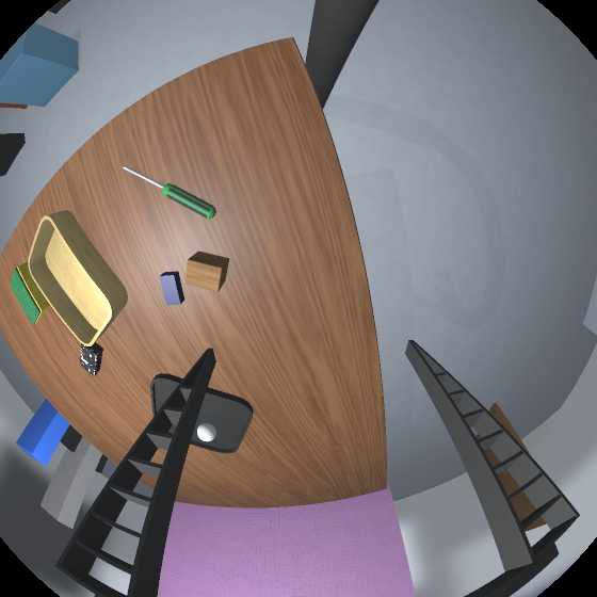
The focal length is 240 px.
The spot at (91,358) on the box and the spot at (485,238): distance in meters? approx 1.47 metres
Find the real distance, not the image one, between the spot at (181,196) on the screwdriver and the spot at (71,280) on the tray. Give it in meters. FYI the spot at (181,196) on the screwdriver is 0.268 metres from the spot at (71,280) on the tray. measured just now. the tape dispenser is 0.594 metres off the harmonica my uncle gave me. Using the given value, 0.268 metres.
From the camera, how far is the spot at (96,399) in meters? That's 0.406 metres.
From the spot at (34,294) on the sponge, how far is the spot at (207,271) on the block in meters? I get 0.41 metres.
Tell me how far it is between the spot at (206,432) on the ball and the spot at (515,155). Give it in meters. It comes to 1.626 metres.
